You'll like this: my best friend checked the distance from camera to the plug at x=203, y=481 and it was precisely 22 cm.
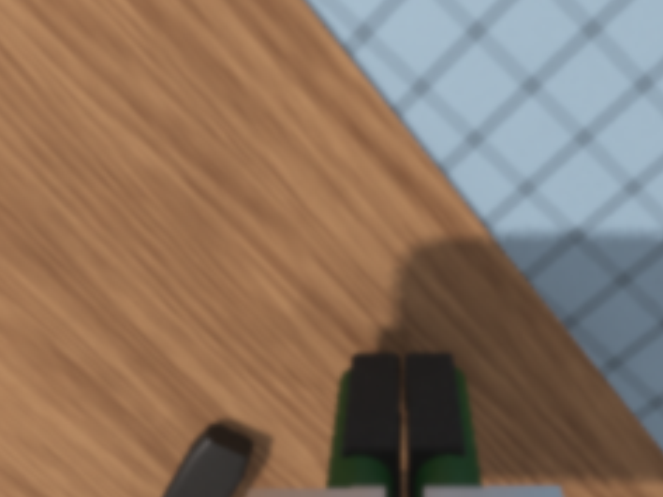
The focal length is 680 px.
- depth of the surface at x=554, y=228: 18 cm
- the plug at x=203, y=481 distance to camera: 22 cm
